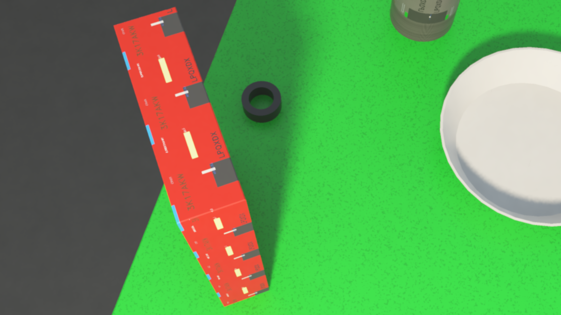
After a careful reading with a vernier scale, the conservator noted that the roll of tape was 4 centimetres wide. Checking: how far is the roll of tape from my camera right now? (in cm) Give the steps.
Real size = 4.0 cm, as given
Edges: (242, 104), (281, 99)
Apparent size = sqrt((281 - 242)**2 + (104 - 99)**2) = 39 px
Focal length ~ 670 px
Depth = focal length * real size / apparent size = 670 * 4.0 / 39 = 68.7 cm
